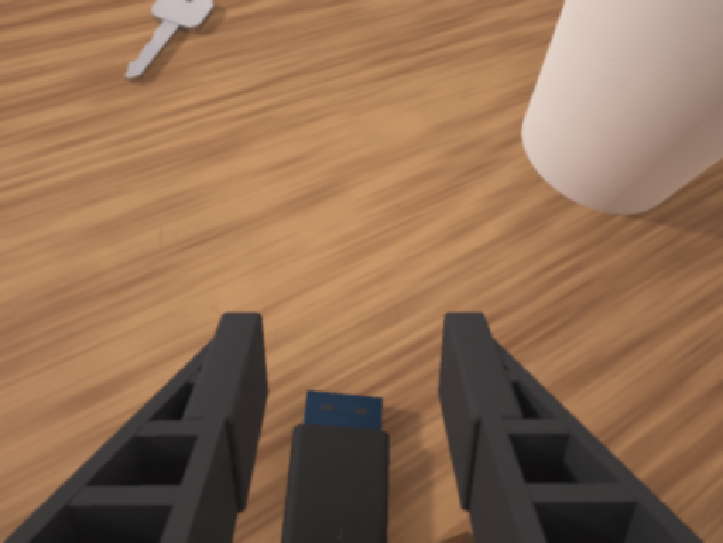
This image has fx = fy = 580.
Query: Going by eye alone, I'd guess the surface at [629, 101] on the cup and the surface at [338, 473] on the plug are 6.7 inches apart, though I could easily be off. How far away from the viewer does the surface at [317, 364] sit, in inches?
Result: About 6.4 inches
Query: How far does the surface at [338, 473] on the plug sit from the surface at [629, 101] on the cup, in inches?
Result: About 5.1 inches
